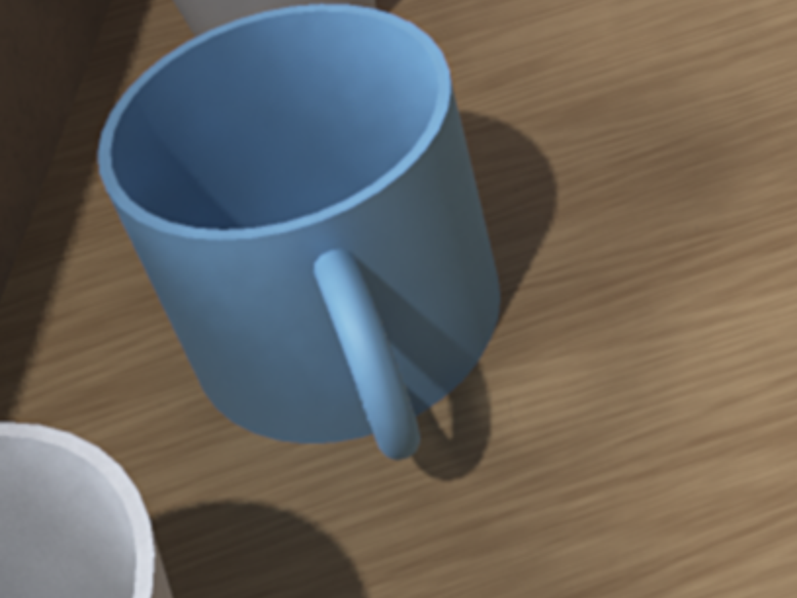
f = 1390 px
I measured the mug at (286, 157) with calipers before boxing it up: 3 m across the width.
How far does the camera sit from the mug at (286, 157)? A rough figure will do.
About 16 inches.
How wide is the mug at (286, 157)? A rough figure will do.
3 m can't be right. It looks like about 3 inches.
